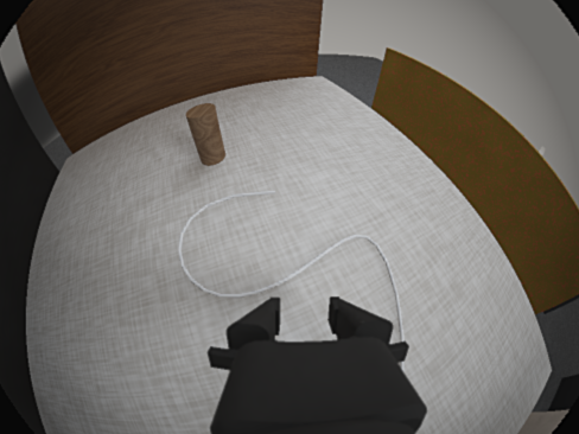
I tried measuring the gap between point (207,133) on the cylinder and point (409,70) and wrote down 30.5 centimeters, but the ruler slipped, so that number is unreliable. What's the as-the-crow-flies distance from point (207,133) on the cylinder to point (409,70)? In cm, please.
58.2
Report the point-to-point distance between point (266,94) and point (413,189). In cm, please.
34.5
